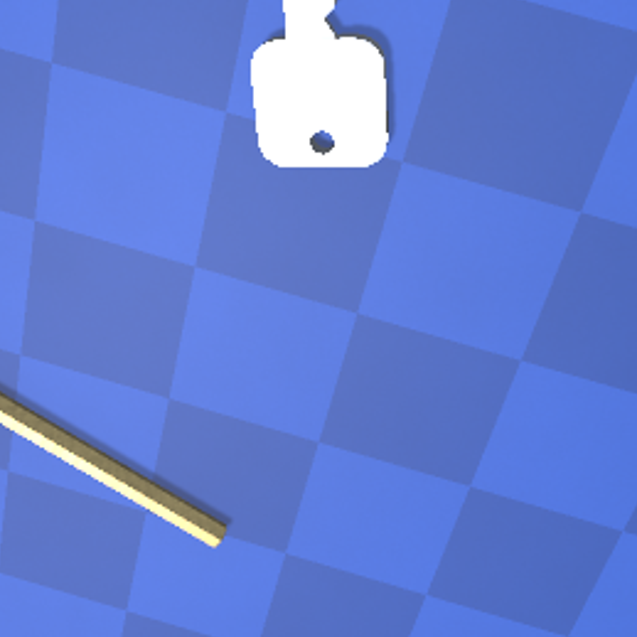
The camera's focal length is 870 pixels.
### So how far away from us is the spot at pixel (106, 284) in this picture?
Its depth is about 15.7 centimeters.

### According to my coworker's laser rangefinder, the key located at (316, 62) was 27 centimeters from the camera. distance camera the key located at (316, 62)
The camera is 27 centimeters from the key located at (316, 62).

